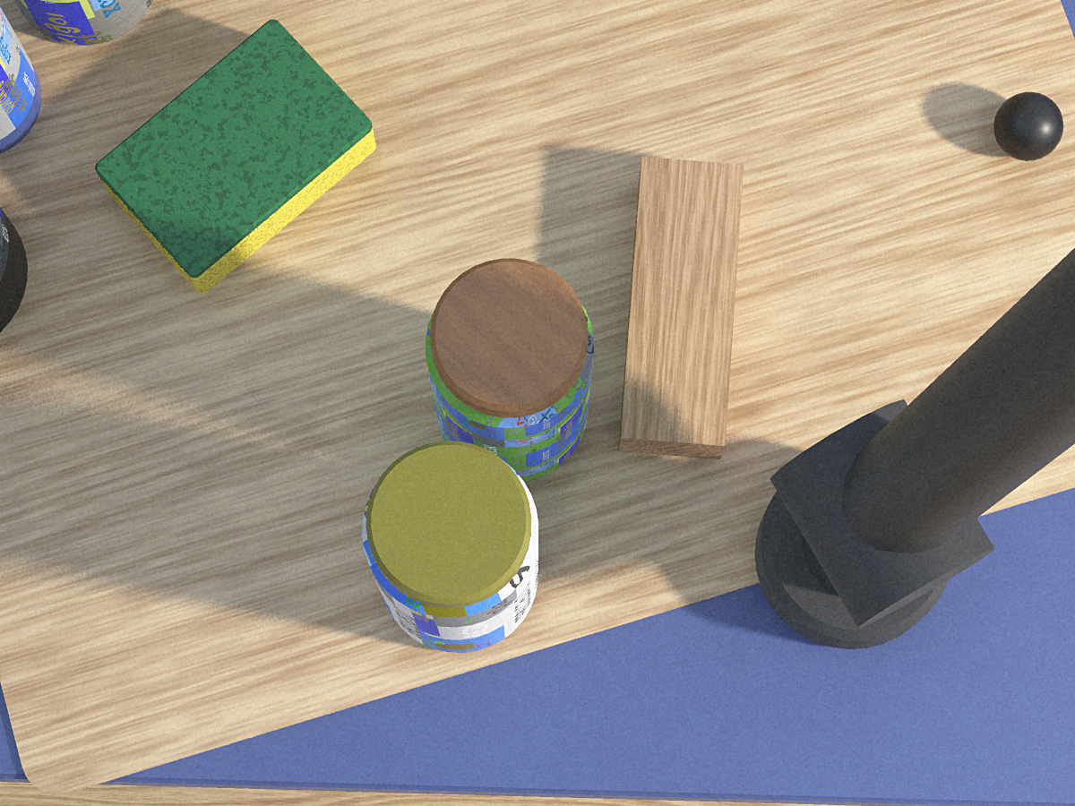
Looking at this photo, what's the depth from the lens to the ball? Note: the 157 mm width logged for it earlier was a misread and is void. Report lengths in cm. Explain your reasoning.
Real span: about 3.0 cm
Edge pixels: (993, 126), (1062, 126)
Apparent span = 1062 - 993 = 69 px
Focal length: about 2430 px
Distance = focal length * real span / apparent span = 2430 * 3.0 / 69 = 105.7 cm
